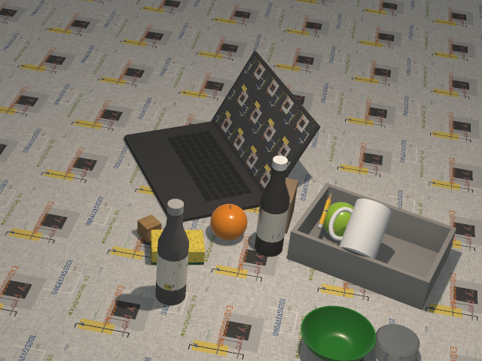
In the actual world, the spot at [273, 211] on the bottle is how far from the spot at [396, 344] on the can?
1.2 feet
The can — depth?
5.9 feet
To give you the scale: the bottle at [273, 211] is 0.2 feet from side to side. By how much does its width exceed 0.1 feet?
0.1 feet
